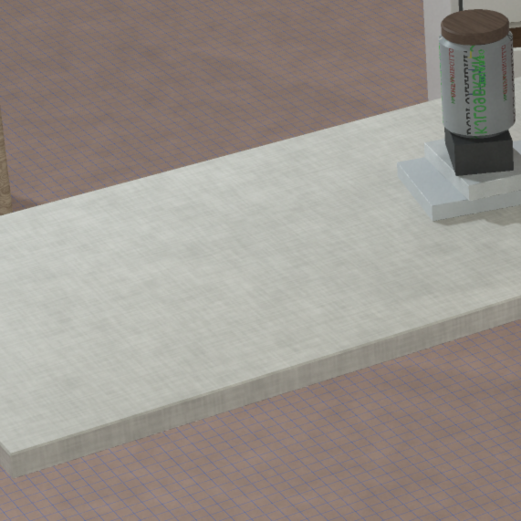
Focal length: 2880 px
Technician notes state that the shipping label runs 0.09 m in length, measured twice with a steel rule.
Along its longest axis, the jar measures 0.15 m.
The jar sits 3.34 m from the camera.
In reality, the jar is 0.08 m wide.
